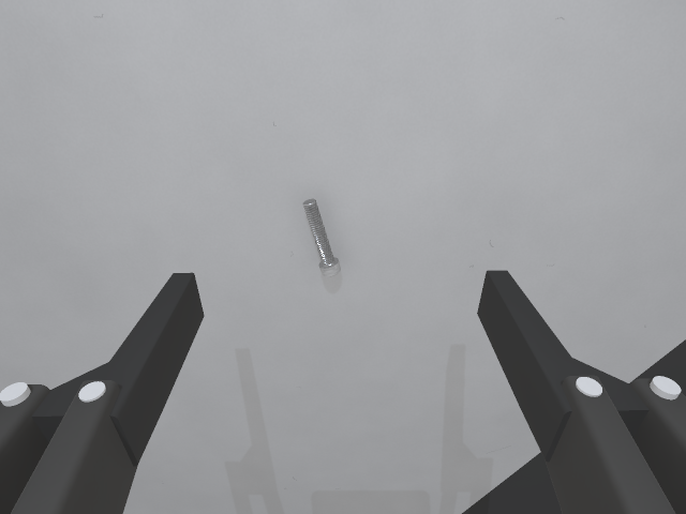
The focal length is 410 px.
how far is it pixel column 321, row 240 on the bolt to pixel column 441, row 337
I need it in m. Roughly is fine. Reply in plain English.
Just about 0.07 m.
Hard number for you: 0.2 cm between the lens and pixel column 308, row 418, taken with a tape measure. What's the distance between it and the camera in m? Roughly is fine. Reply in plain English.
About 0.2 m, going by the photo. Is 0.2 cm a typo?
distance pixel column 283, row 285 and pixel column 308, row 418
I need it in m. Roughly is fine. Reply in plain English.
About 0.08 m.
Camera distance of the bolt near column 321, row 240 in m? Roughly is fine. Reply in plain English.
It's about 0.15 m away.
